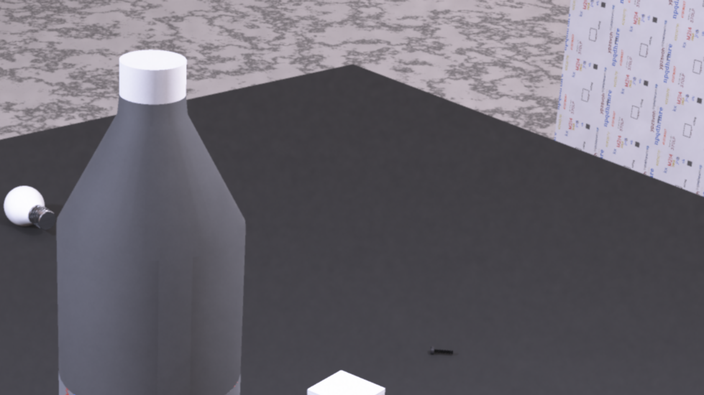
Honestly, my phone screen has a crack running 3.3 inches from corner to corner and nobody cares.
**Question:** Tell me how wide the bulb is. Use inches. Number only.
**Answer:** 1.2

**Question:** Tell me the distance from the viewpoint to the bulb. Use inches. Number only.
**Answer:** 51.3

